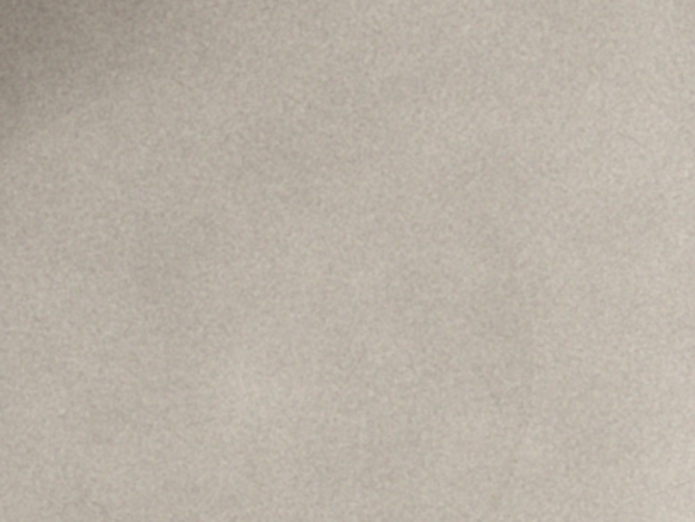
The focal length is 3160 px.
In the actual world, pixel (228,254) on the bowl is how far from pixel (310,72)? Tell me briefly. Approximately 2.8 centimetres.
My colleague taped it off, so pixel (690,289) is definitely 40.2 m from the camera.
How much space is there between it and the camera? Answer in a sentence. 40.2 m can't be right. It looks like about 40.2 centimetres.
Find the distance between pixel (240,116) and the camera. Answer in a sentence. It's 41.5 centimetres away.
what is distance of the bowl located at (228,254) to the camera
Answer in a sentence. It's roughly 40.7 centimetres from the lens.
